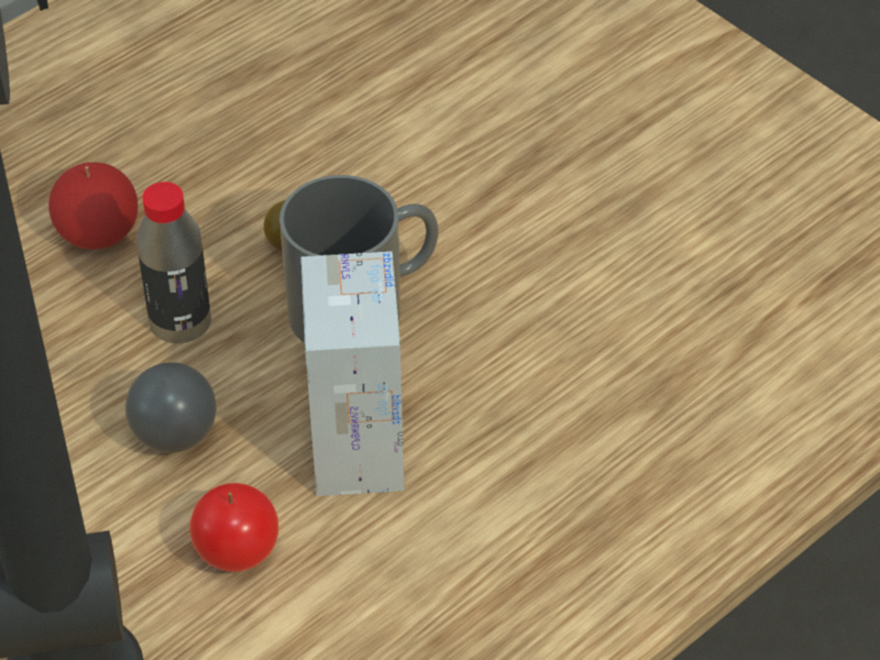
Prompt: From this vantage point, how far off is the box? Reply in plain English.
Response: 1.5 metres from the camera.

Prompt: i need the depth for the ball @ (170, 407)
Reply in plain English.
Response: Around 1.58 metres.

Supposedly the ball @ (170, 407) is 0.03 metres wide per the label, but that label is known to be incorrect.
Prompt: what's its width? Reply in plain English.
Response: I'd estimate 0.07 metres.

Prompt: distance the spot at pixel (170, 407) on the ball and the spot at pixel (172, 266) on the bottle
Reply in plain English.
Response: The distance is about 0.12 metres.

